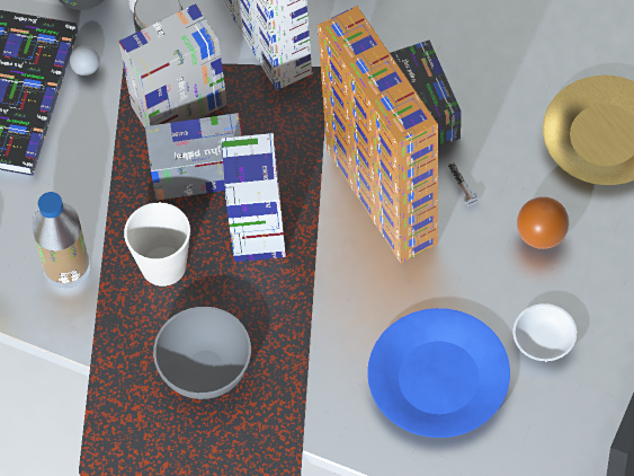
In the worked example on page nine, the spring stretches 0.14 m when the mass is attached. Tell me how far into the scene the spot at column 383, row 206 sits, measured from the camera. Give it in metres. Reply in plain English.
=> The distance between the lens and the spot at column 383, row 206 is 3.4 m.
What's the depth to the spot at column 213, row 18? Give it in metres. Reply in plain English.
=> The camera depth at the spot at column 213, row 18 is 3.65 m.
